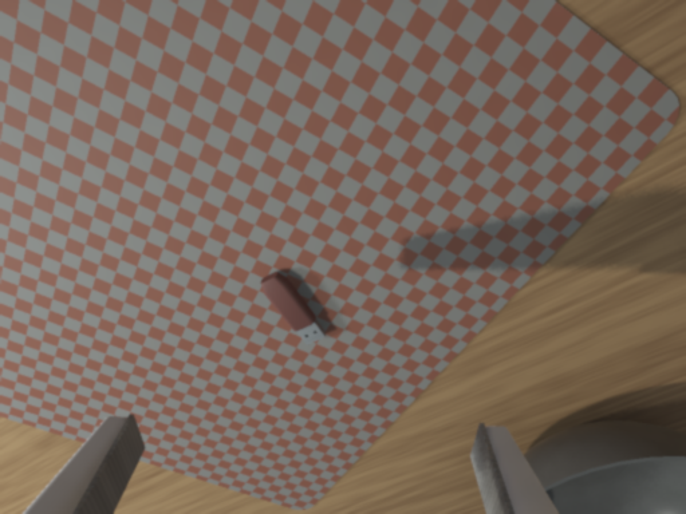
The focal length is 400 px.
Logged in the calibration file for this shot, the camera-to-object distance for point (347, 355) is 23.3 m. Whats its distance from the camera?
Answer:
It looks closer to 23.3 centimeters, so I'd double-check that 23.3 m.
